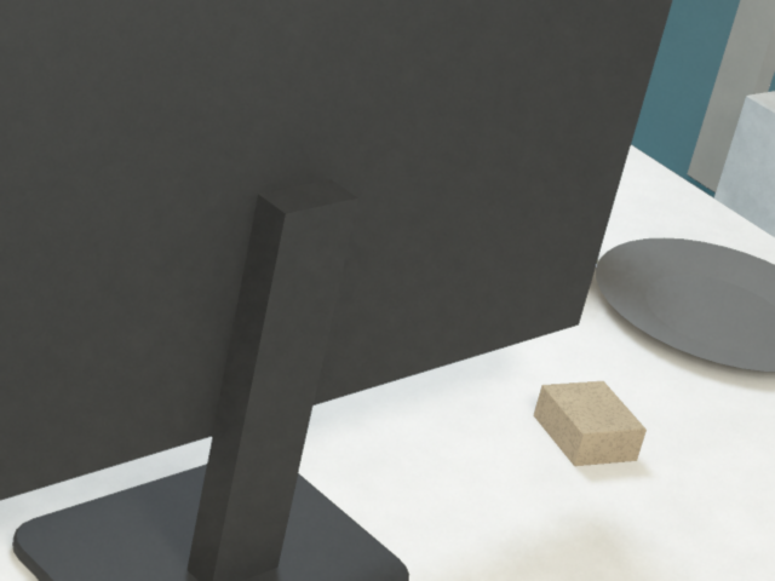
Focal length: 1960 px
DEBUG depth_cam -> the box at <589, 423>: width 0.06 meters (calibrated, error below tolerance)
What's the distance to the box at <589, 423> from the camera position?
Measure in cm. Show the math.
True span: about 6.0 cm (from the question)
Edges: (541, 426), (639, 420)
Span in pixels = sqrt((639 - 541)^2 + (426 - 420)^2) = 98 px
Distance from the camera = focal length * true span / span in pixels = 1960 * 6.0 / 98 = 120.0 cm
